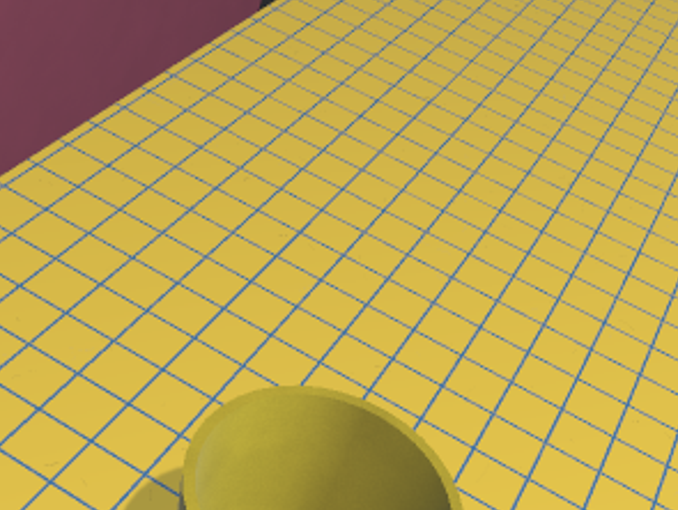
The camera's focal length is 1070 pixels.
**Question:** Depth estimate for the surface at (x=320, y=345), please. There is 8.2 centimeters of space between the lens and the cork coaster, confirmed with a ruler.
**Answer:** 43.9 centimeters.

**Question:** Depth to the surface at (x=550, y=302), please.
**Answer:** 50.4 centimeters.

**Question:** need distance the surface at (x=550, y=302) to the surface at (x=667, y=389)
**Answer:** 6.4 centimeters.

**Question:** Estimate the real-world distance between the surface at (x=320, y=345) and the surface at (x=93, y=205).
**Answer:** 12.2 centimeters.

